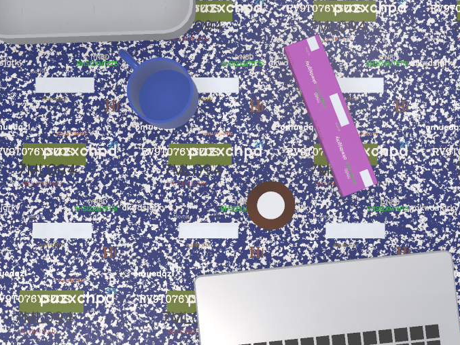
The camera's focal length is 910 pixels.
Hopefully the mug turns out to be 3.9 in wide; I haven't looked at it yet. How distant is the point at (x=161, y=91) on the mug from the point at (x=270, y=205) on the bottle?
9.4 in
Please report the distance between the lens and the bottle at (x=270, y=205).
39.2 in
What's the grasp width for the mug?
3.3 in
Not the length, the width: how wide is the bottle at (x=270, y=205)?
2.1 in
